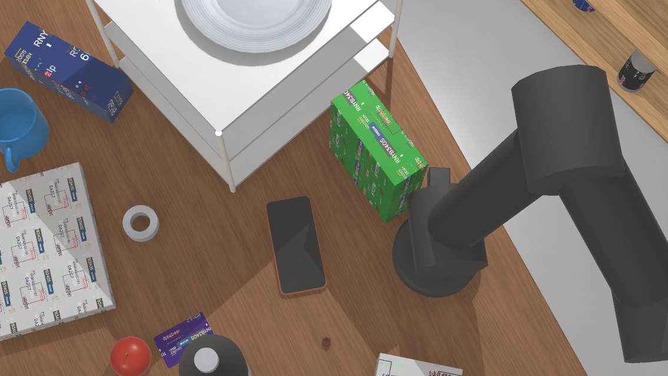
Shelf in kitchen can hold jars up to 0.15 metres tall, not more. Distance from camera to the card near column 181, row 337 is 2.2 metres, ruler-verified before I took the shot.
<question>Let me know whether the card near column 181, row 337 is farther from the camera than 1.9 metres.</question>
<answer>Yep.</answer>
